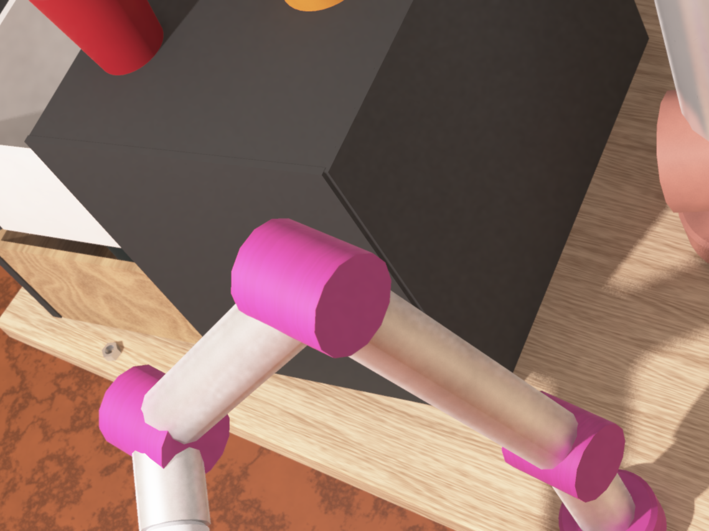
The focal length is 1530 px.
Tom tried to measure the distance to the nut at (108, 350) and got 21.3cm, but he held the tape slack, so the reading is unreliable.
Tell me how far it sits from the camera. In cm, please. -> 150.8
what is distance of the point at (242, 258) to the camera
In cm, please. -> 81.5
